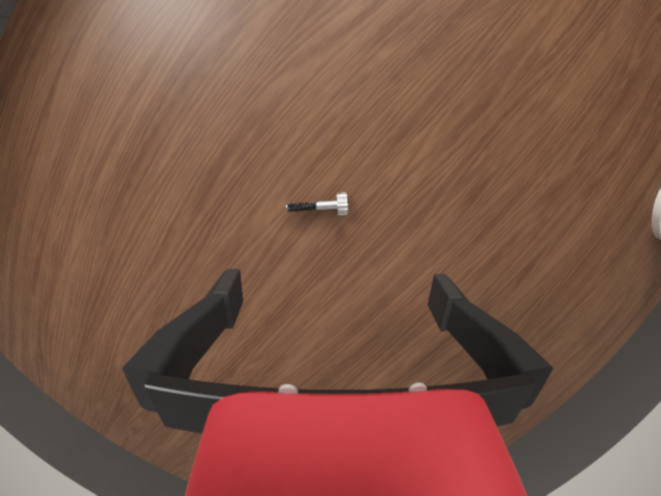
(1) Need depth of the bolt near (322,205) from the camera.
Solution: 25.1 cm.
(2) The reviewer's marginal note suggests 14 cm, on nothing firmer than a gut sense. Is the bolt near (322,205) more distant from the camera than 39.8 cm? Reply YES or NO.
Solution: NO.
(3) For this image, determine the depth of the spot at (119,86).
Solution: 21.3 cm.
